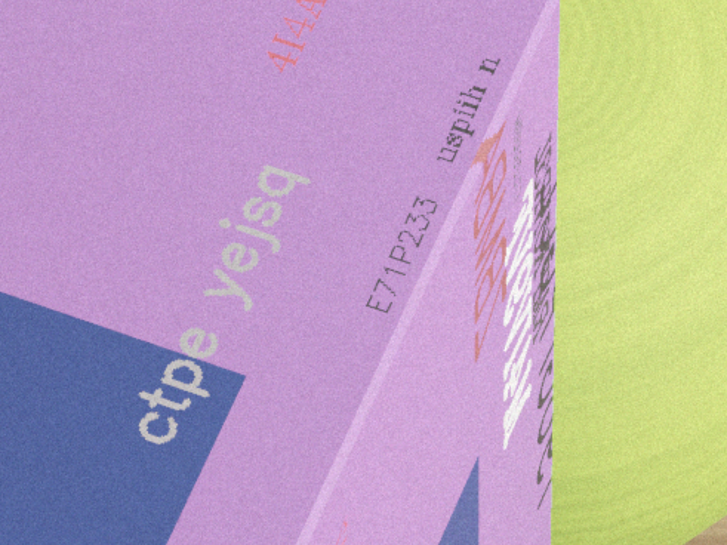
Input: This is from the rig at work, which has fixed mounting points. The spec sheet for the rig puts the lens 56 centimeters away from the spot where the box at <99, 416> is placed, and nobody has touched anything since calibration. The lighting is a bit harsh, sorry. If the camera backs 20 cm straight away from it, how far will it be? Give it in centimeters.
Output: 76 cm.
